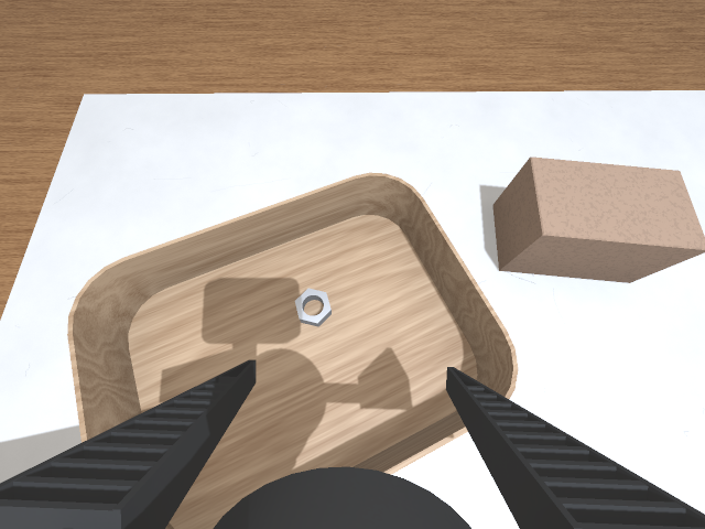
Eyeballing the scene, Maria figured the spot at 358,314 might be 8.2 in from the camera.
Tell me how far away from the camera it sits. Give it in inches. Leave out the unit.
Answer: 10.5
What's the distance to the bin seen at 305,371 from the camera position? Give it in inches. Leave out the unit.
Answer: 9.8
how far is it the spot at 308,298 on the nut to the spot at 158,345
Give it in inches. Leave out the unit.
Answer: 4.8
